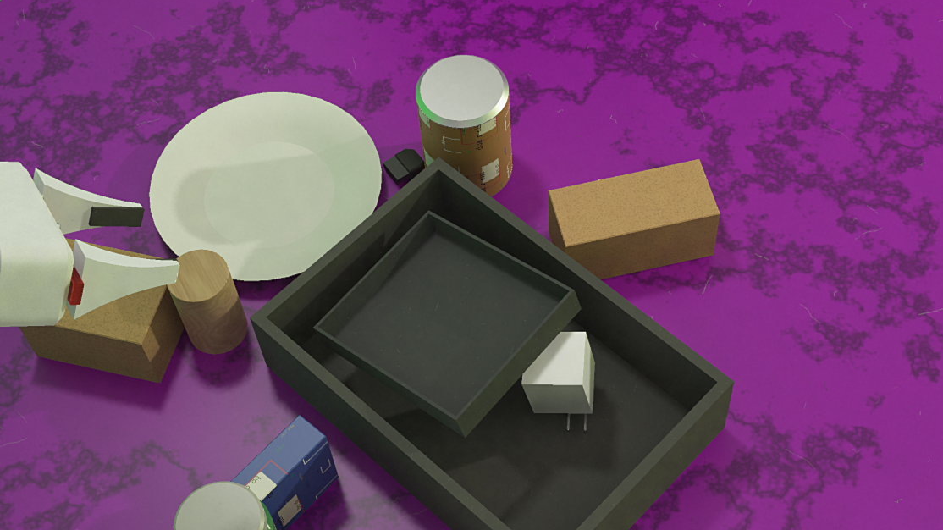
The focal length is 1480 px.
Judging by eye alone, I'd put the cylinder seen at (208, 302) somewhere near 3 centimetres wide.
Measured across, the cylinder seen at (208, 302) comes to 5 centimetres.
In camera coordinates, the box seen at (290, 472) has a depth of 104 centimetres.
